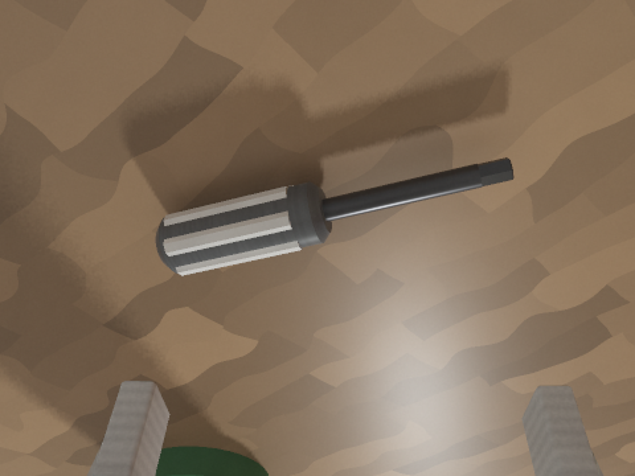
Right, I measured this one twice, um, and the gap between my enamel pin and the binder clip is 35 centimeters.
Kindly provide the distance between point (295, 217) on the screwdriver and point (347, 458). 22.2 centimeters.
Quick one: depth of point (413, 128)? 17.8 centimeters.
